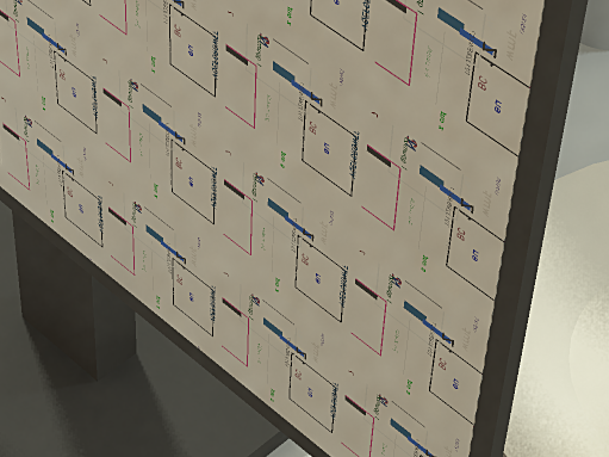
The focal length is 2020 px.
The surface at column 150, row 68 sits 29 in from the camera.
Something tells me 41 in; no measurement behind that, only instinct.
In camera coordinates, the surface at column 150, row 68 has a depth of 29 in.
